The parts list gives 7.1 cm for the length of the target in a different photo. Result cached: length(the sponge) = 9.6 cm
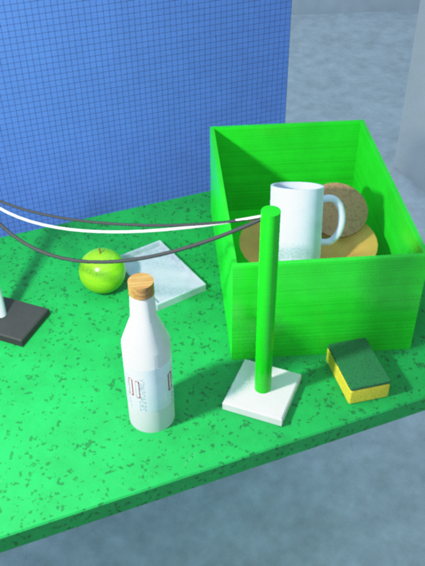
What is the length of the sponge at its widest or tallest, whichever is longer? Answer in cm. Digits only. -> 9.6
